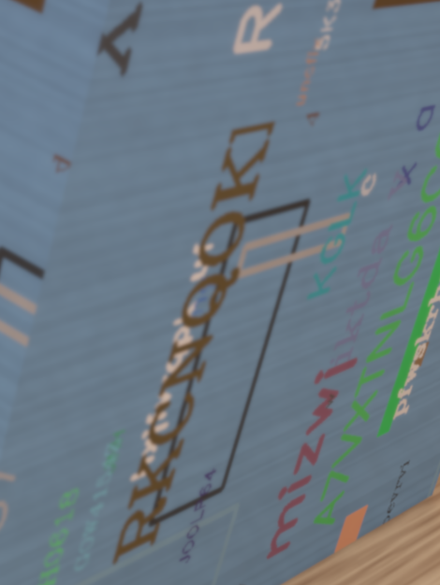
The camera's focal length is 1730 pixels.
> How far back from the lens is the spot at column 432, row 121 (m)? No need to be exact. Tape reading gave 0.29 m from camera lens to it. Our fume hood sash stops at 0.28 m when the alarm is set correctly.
0.29 m, as you mentioned.
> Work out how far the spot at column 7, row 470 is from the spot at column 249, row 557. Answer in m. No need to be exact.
I get 0.09 m.
